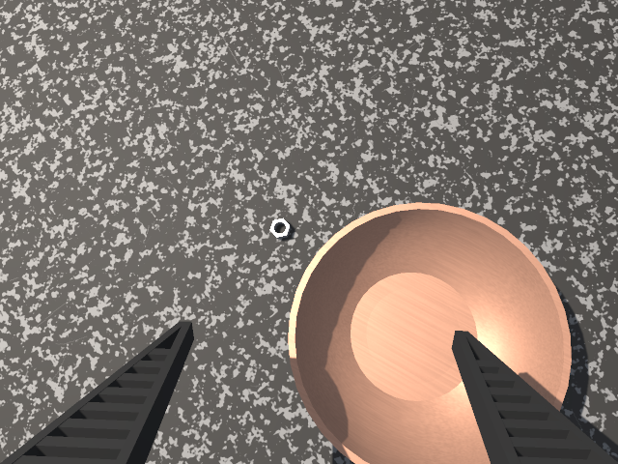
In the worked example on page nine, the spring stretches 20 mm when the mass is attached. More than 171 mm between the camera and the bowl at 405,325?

Yes.

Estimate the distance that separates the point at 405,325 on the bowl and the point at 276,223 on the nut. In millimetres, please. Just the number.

85

